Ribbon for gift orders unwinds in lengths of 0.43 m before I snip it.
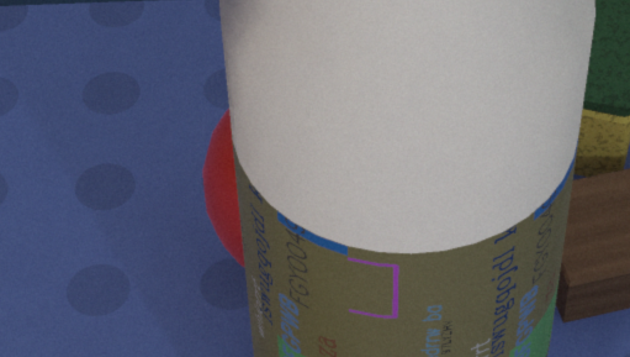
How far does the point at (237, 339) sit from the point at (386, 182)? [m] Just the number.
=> 0.195
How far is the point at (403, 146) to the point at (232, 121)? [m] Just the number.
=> 0.052
